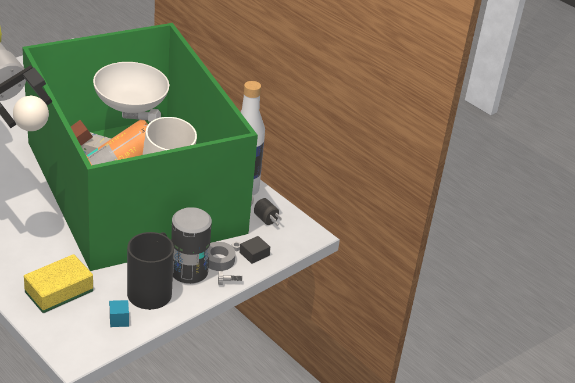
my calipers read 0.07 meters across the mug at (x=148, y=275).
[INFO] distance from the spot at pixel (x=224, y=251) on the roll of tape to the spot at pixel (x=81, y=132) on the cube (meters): 0.35
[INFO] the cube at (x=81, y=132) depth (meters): 1.96
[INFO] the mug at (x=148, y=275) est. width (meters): 0.07
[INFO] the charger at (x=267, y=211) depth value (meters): 1.89
